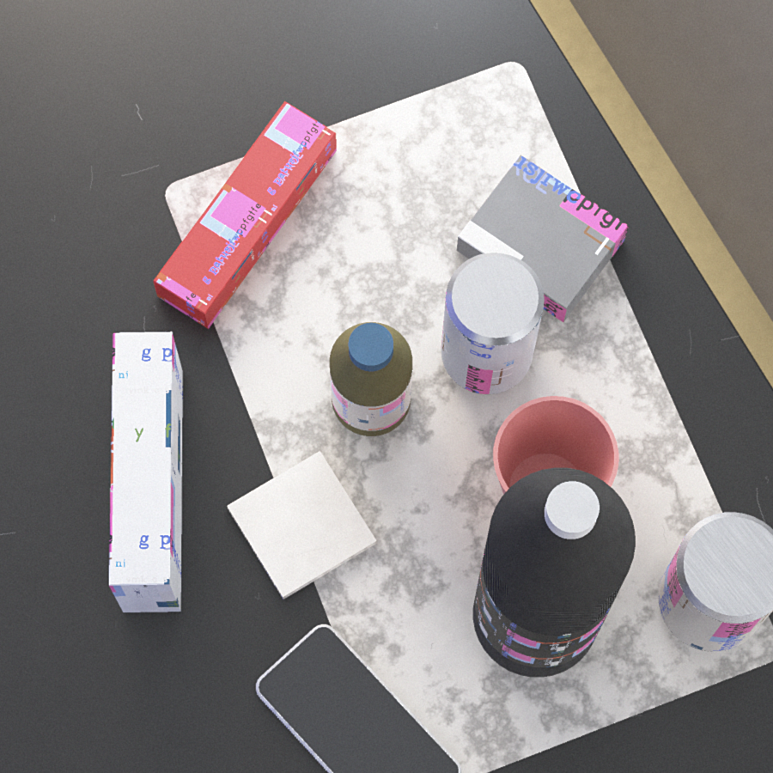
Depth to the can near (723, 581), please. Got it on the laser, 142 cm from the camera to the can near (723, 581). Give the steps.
Distance from the camera: about 142.0 cm (your figure)
So the depth is 142.0 cm.
